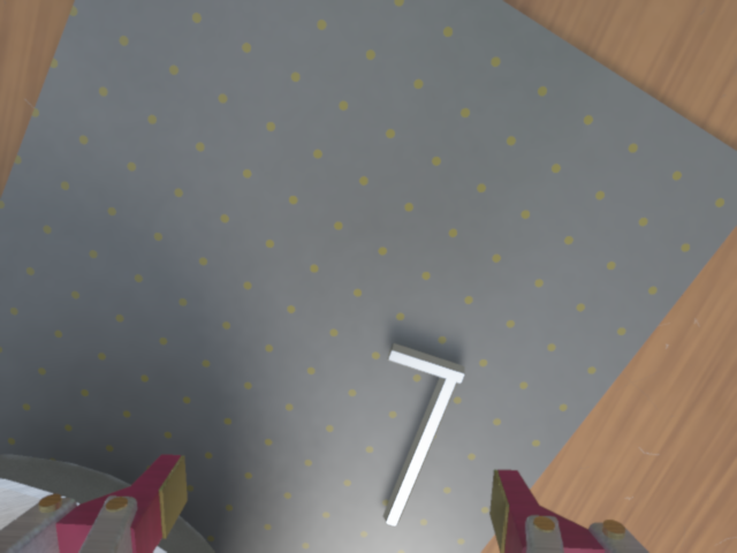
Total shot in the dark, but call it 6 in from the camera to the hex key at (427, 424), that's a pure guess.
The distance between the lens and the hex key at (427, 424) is 8 in.
